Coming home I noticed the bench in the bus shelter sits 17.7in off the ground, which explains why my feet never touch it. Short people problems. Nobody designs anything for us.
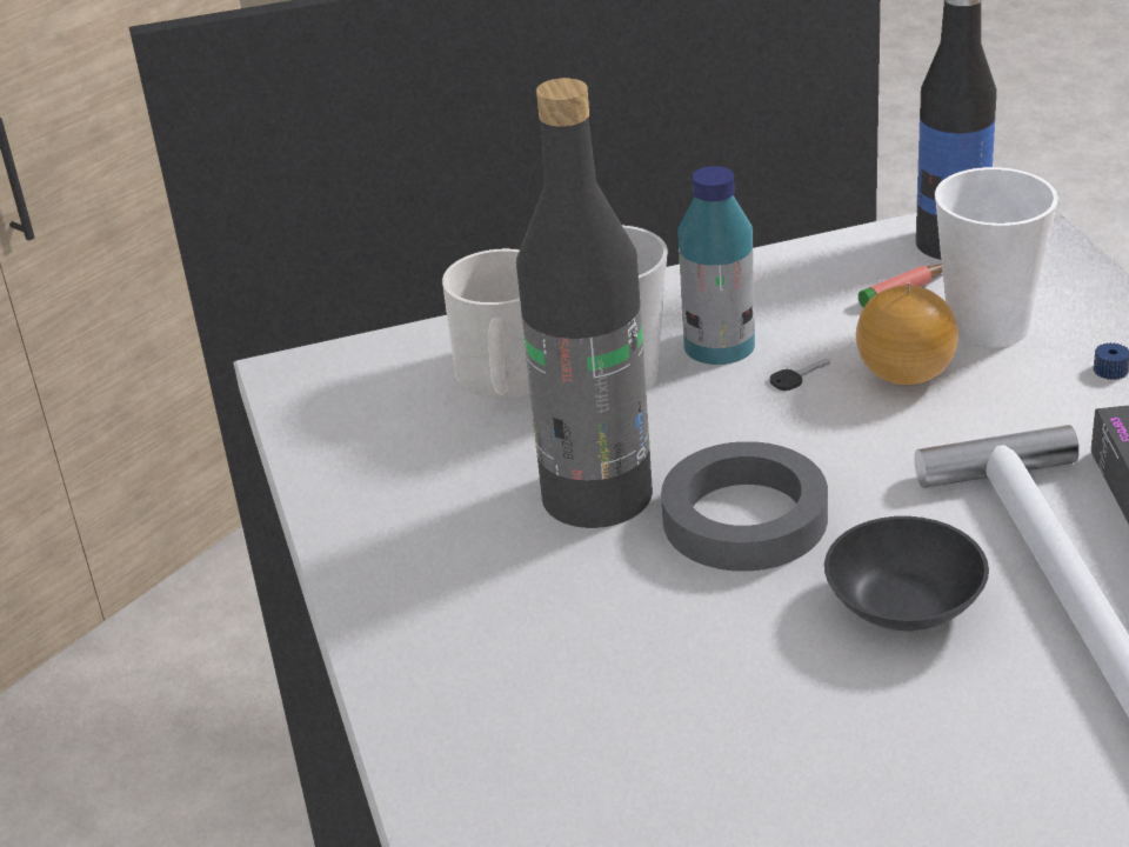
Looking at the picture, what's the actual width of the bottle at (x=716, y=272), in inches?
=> 2.1
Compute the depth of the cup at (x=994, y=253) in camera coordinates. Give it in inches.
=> 53.5
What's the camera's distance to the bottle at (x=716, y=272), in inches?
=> 53.5
